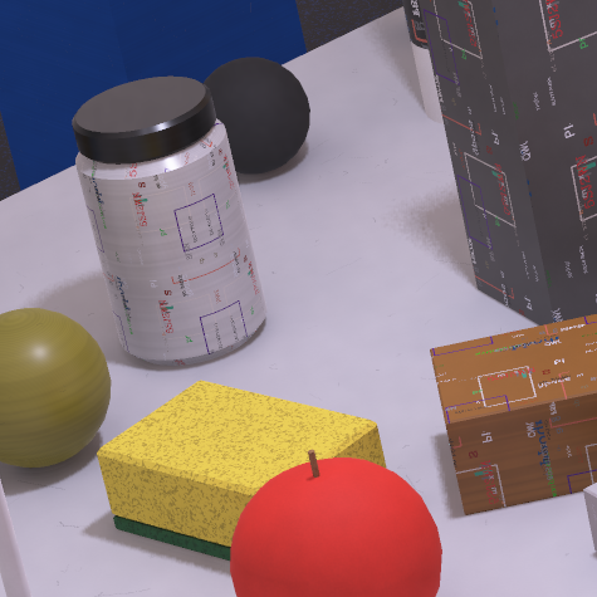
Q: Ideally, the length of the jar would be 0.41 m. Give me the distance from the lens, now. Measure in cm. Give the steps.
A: Physical span ≈ 12.5 cm
Edge pixels: (134, 82), (204, 360)
Span in pixels = sqrt((204 - 134)^2 + (360 - 82)^2) = 287 px
Focal length ≈ 3550 px
Depth = focal length * physical span / span in pixels = 3550 * 12.5 / 287 = 154.6 cm
